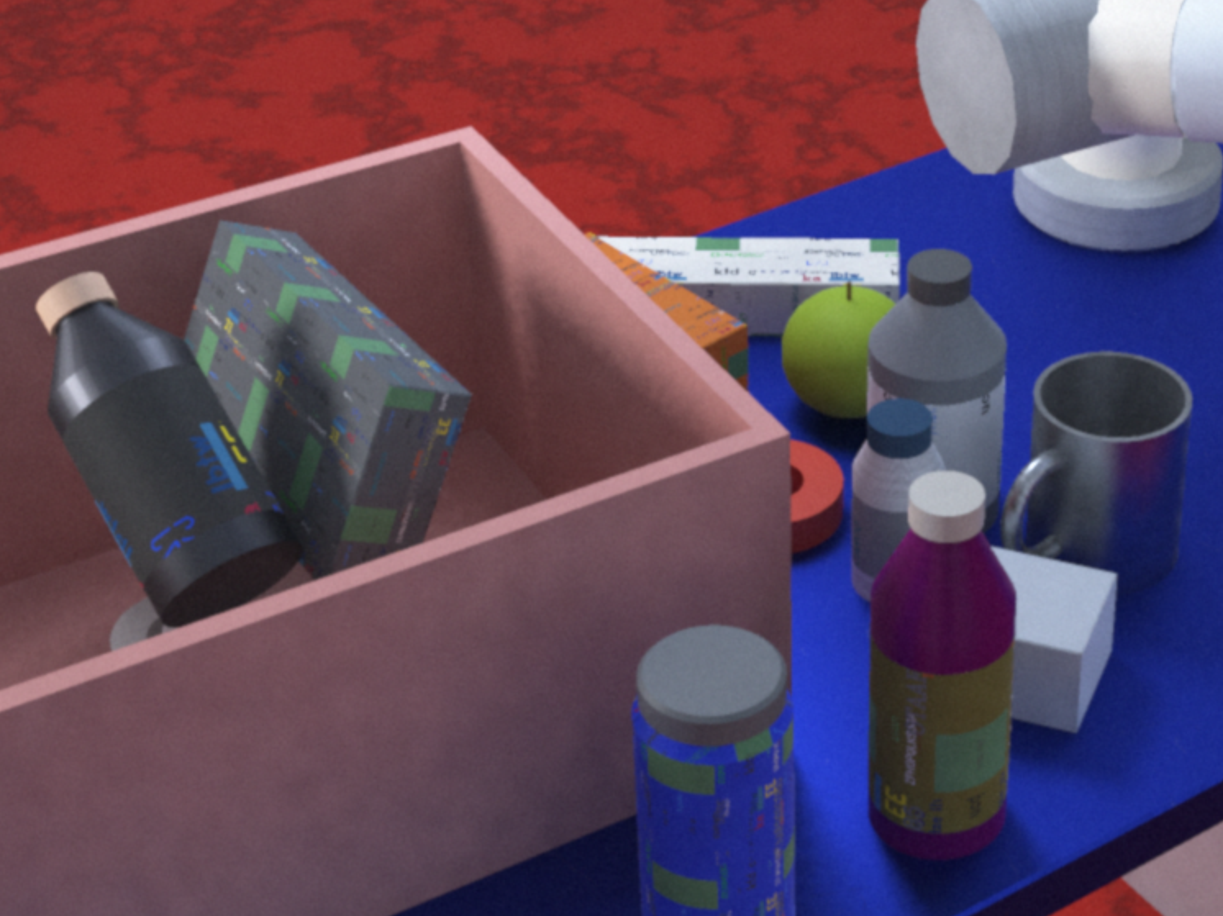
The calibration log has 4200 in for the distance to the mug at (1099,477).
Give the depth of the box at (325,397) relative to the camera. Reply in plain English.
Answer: I'd say 43.9 in.
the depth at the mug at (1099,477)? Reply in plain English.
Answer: It looks closer to 49.2 in, so I'd double-check that 4200 in.
